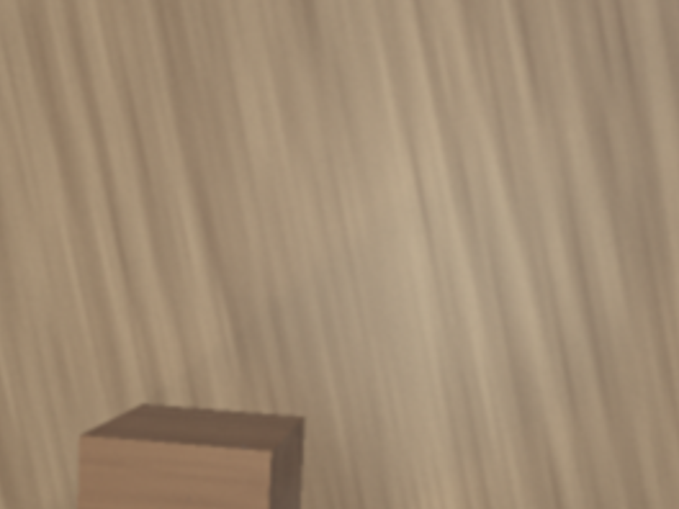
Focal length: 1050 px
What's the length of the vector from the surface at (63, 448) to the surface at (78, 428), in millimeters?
As the crow flies, the surface at (63, 448) to the surface at (78, 428) is 5 mm.
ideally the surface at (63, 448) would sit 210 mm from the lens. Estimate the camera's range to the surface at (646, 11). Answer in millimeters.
Relative to the camera, the surface at (646, 11) sits at a depth of 190 mm.
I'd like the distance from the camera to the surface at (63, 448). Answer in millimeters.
In camera coordinates, the surface at (63, 448) has a depth of 207 mm.
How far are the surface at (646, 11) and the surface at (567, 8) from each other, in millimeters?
The distance from the surface at (646, 11) to the surface at (567, 8) is 14 mm.
